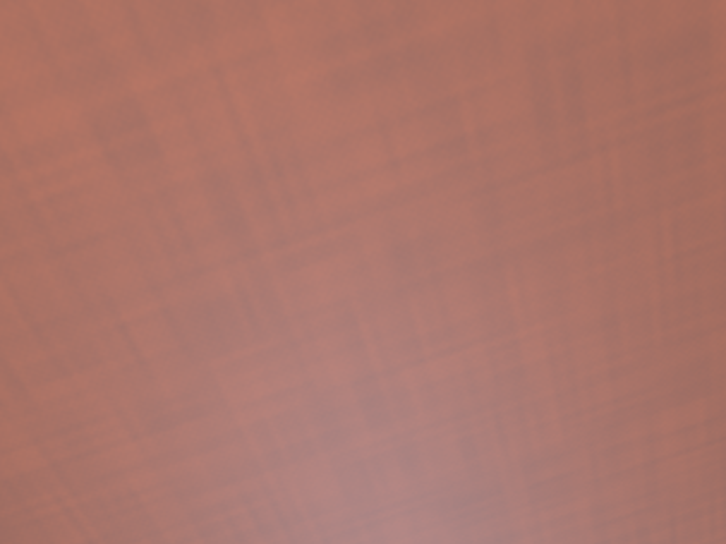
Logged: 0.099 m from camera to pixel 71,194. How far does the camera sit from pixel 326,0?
0.094 m.

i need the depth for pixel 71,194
0.099 m.

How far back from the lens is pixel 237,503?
0.132 m.

